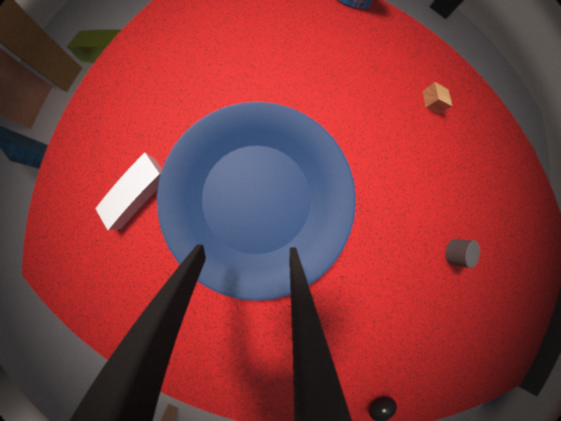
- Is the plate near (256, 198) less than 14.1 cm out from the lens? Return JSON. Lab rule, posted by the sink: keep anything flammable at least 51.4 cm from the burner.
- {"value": false}
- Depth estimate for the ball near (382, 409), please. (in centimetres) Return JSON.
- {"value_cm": 18}
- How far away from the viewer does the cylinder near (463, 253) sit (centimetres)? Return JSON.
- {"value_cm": 19.7}
